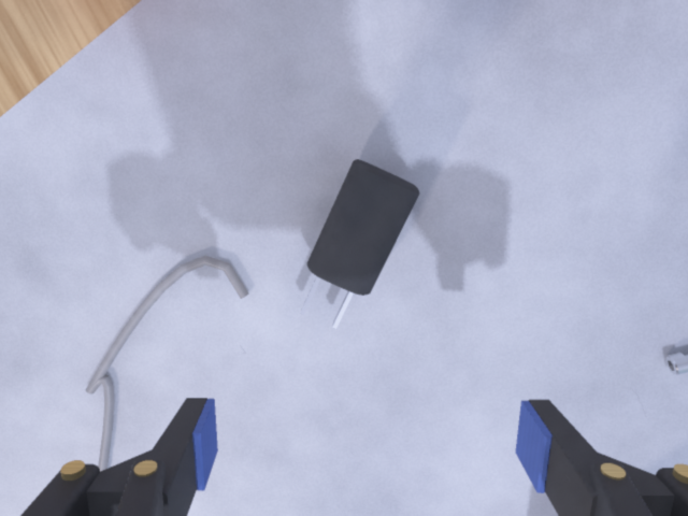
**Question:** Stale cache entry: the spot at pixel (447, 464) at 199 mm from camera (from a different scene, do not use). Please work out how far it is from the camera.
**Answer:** 218 mm.

